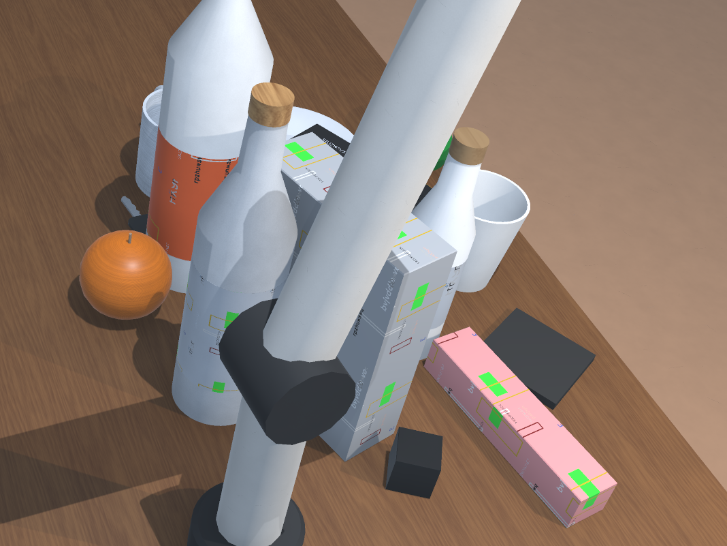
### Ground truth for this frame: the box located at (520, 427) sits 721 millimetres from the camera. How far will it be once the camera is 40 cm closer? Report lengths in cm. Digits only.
32.1

